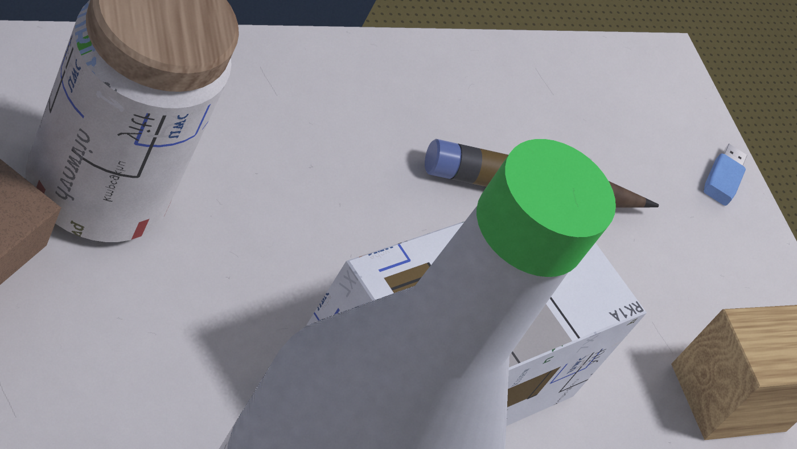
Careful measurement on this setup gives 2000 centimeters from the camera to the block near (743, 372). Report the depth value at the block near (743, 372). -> It looks closer to 76.6 centimeters, so I'd double-check that 2000 centimeters.
